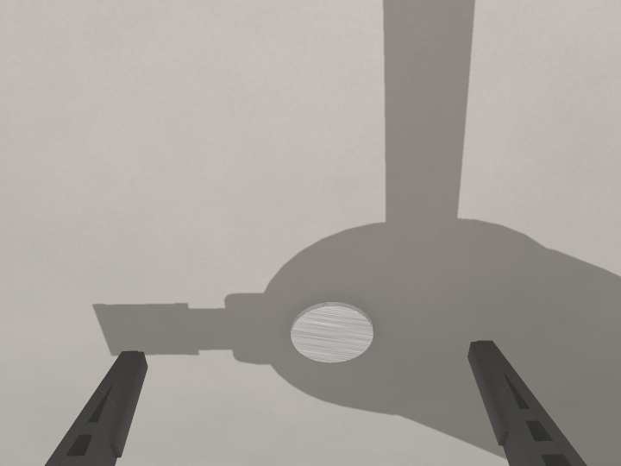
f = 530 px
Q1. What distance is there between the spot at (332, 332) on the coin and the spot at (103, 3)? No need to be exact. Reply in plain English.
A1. Looks like 9 cm.

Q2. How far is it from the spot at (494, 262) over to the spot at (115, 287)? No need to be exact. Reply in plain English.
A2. It's about 9 cm.

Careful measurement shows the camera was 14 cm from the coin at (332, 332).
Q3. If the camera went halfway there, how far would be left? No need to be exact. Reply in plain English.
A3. It works out to 7 cm.

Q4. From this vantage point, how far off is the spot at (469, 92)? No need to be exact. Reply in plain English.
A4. The camera is 10 cm from the spot at (469, 92).

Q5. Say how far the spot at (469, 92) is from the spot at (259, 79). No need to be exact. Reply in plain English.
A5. 4 cm

